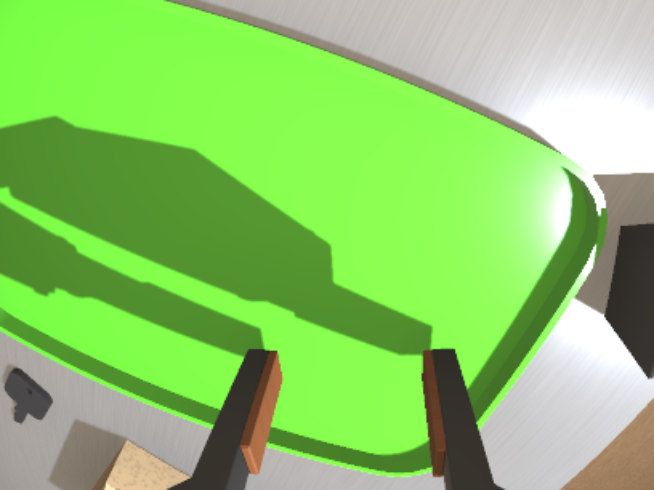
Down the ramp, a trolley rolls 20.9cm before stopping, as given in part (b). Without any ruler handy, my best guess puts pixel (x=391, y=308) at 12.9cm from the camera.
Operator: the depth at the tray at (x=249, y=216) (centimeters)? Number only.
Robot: 11.2
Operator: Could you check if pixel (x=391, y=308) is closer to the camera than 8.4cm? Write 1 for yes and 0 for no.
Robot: 0
